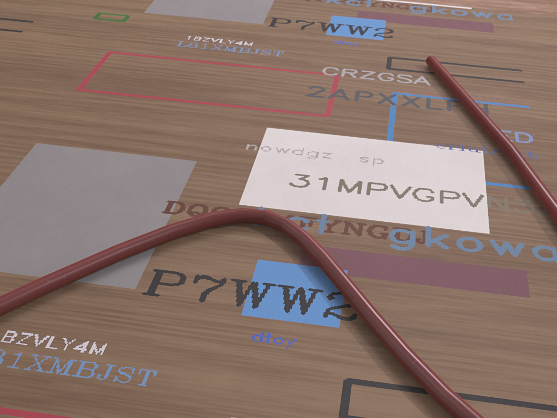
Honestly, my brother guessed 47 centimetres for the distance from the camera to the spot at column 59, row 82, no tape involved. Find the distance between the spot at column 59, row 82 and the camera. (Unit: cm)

54.7 centimetres

